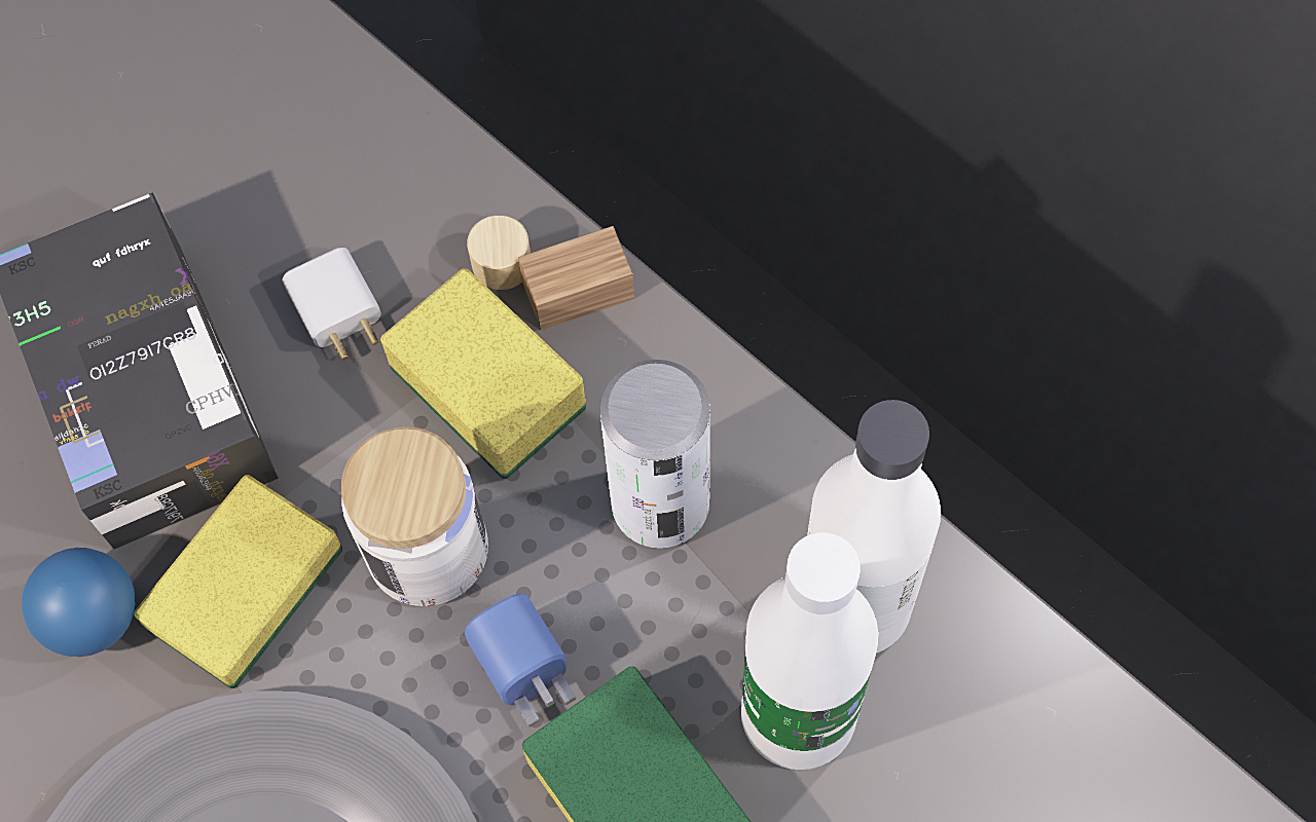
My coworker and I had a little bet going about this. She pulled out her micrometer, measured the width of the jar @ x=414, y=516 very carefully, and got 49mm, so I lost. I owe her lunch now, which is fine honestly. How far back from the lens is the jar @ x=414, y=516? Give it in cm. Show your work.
Real size = 4.9 cm (as stated)
Endpoints: (357, 544), (473, 488)
Size in pixels = √((473 - 357)² + (544 - 488)²) = 129 px
Focal length ≈ 1950 px
Depth = focal length × real size / size in pixels = 1950 × 4.9 / 129 = 74.1 cm
